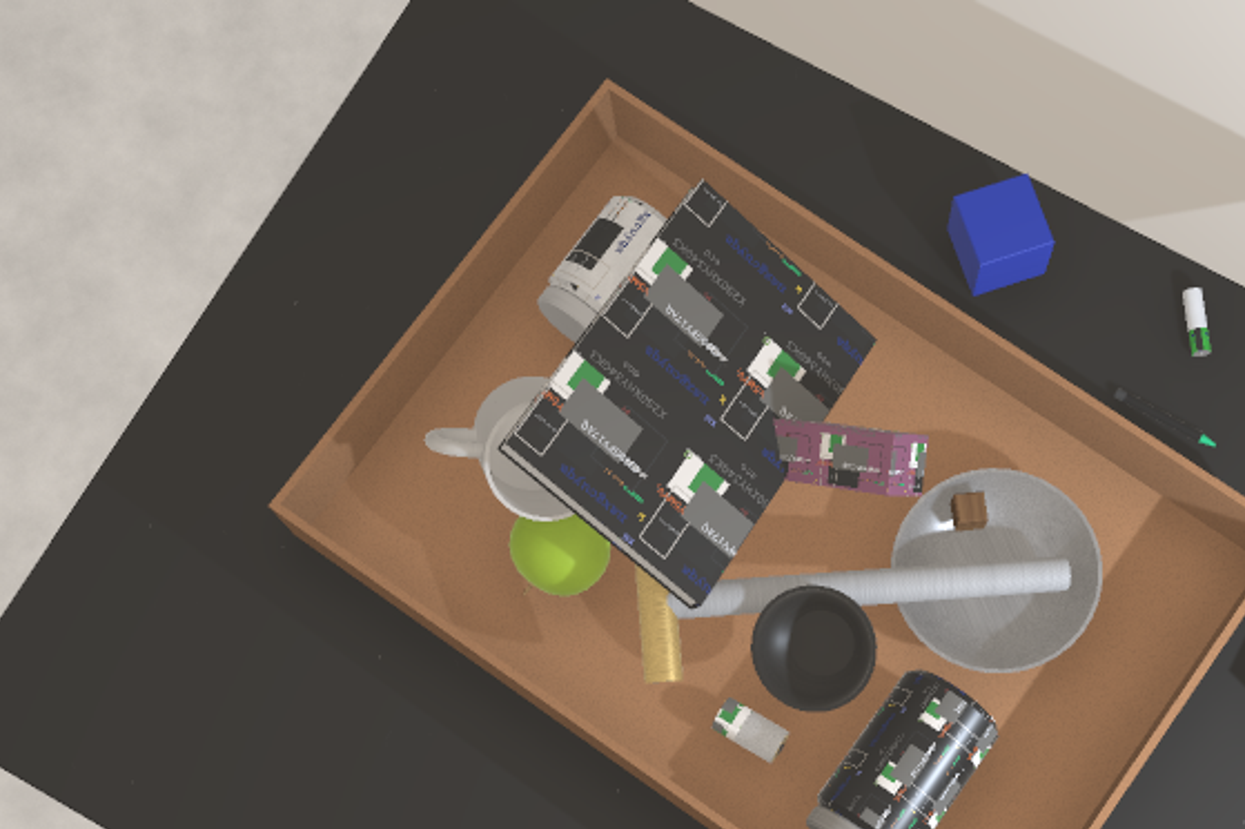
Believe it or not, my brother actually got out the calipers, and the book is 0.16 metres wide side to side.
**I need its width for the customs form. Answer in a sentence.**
The book has a width of 0.16 metres.

